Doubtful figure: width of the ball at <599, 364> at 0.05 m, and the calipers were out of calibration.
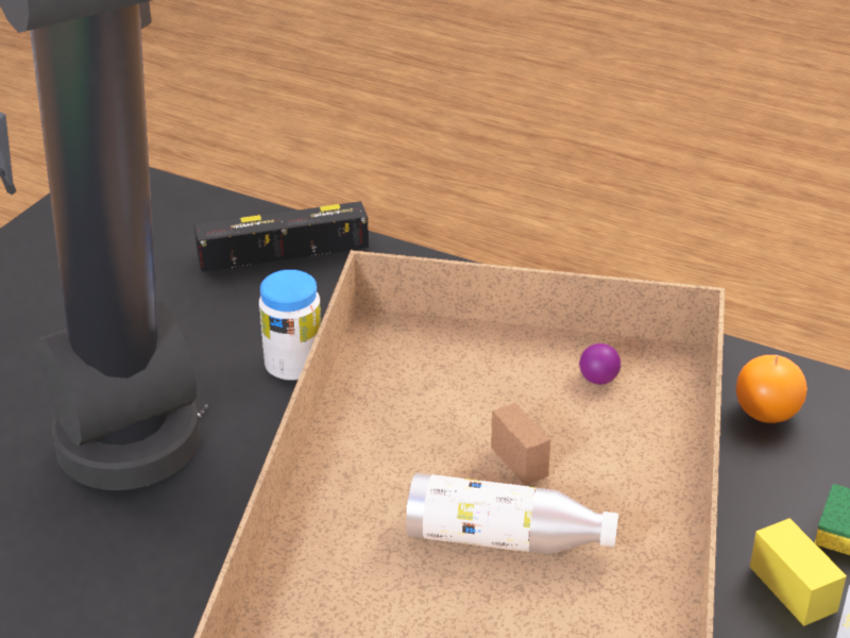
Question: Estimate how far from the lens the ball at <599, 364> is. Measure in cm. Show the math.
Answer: Real span ≈ 4.2 cm
Endpoints: (579, 364), (621, 364)
Apparent span = 621 - 579 = 42 px
Focal length ≈ 1450 px
Distance = focal length · real span / apparent span = 1450 · 4.2 / 42 = 145.0 cm
